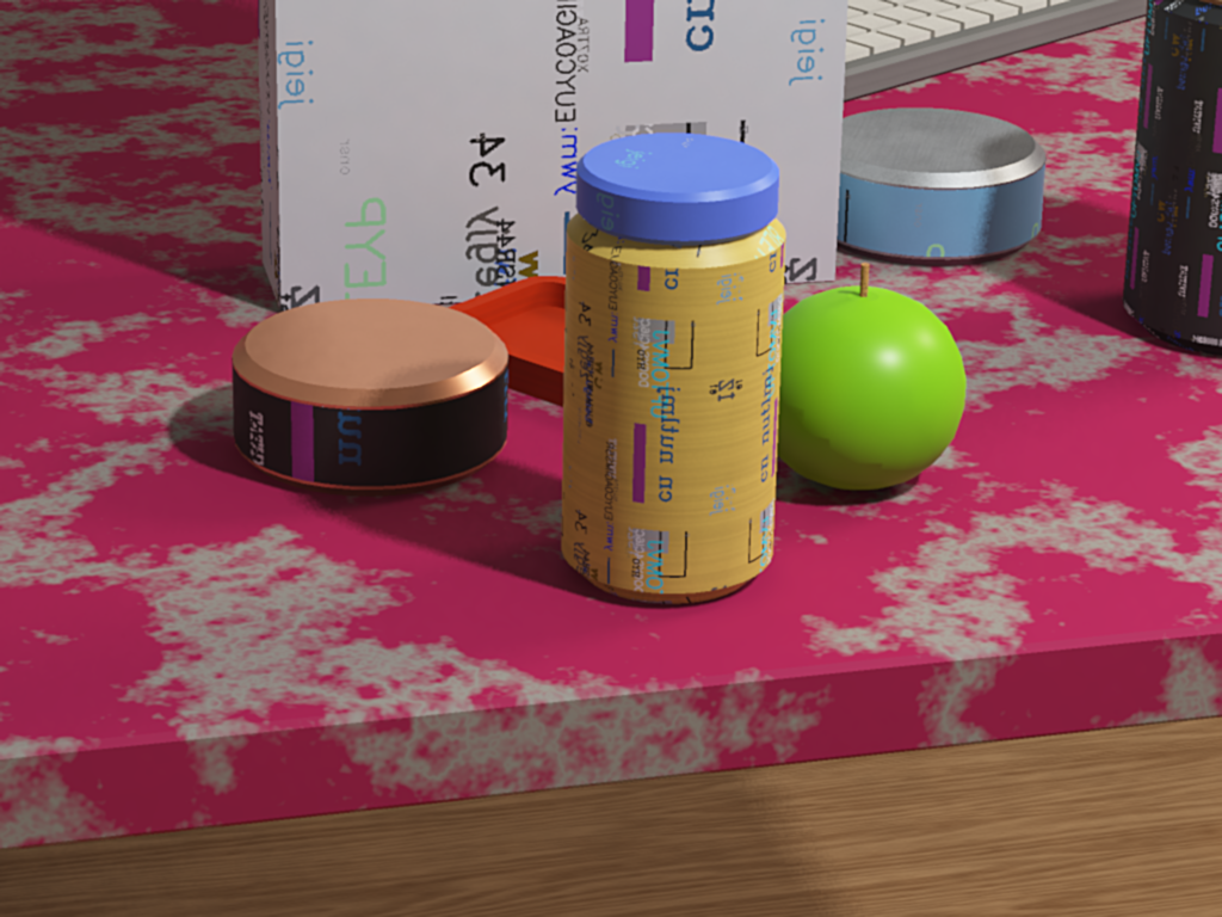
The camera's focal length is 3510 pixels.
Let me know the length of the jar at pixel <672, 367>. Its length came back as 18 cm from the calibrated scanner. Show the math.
True size = 18.0 cm (from the question)
There's nothing to calculate: the length is 18.0 cm.
